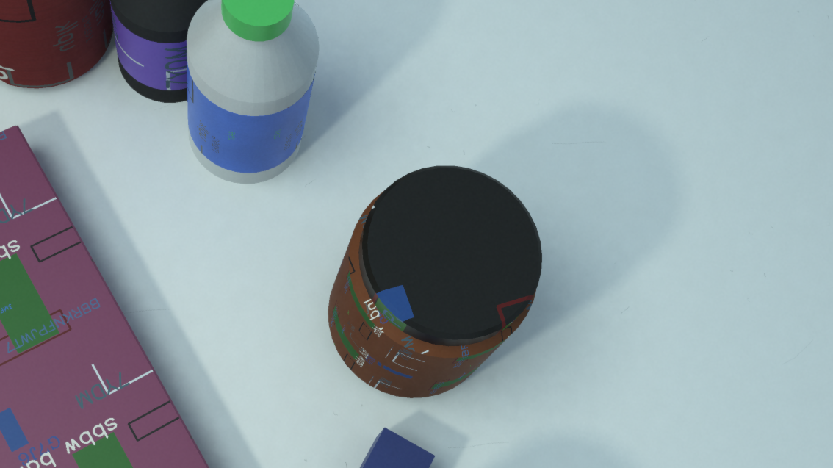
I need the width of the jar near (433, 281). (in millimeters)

82 millimetres

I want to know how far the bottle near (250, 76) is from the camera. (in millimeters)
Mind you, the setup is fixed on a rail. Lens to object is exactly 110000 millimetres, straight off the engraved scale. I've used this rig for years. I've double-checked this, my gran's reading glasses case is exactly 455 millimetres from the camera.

Roughly 499 millimetres. The 110000 millimetres figure must have the wrong number or unit.

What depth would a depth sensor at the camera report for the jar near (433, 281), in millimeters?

480 millimetres

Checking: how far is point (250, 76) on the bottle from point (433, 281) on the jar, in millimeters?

120 millimetres

